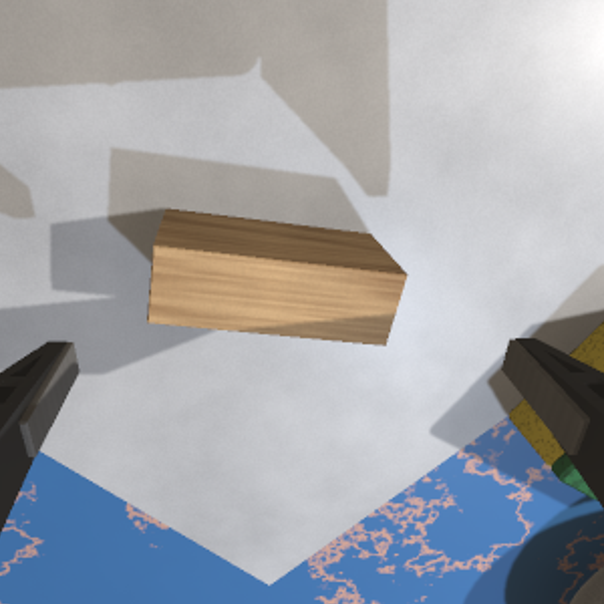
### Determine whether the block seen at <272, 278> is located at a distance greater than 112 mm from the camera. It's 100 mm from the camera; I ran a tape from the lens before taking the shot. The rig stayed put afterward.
no

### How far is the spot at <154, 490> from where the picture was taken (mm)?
162

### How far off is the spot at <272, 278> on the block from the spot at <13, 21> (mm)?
82

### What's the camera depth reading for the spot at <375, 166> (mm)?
119

